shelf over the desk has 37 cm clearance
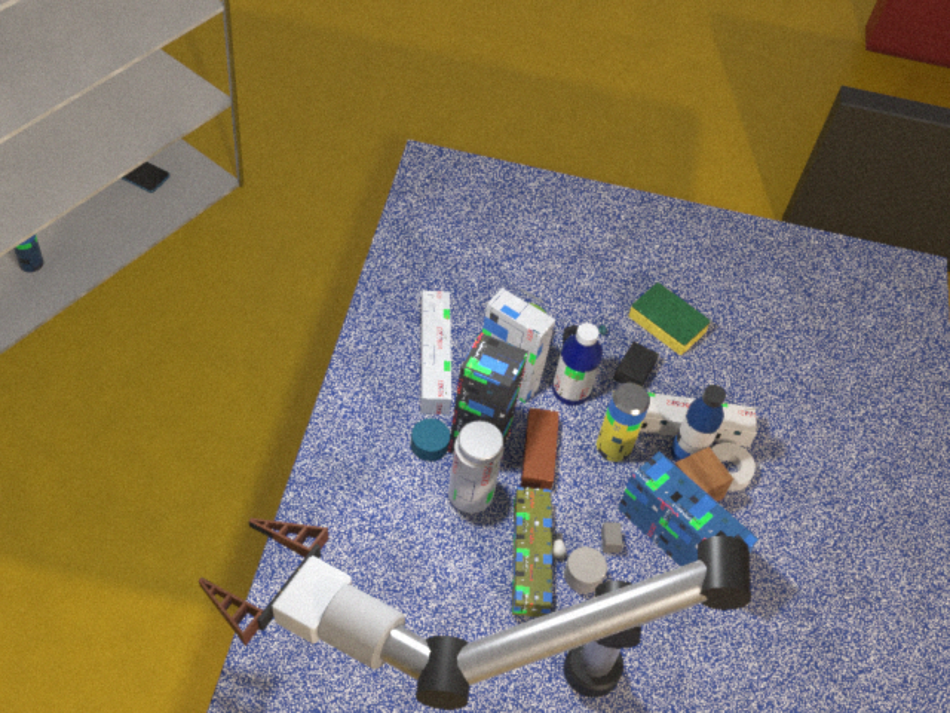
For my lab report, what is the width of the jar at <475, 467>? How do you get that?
Distance from the camera ≈ 157.4 cm
Opposite edges: (453, 463), (497, 470)
Size in the image = √((497 − 453)² + (470 − 463)²) = 45 px
Focal length ≈ 1190 px
Physical size = distance from the camera × size in the image ÷ focal length = 157.4 × 45 ÷ 1190 = 6.0 cm
